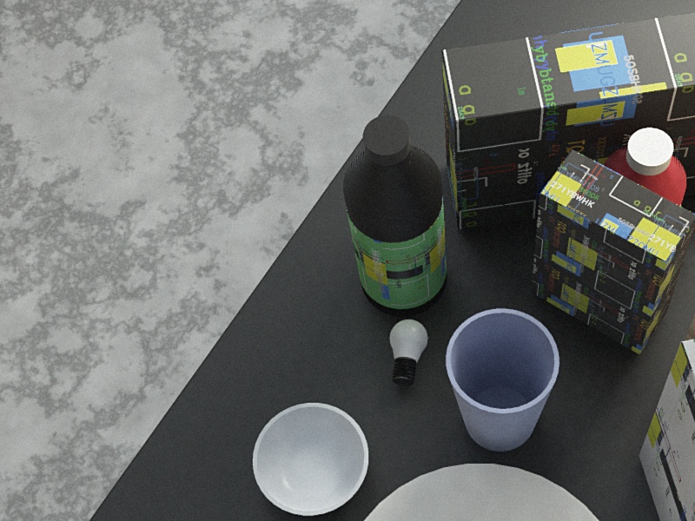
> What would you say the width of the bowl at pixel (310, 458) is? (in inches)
3.3
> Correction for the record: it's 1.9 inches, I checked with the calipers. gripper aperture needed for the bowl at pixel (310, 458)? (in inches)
1.9
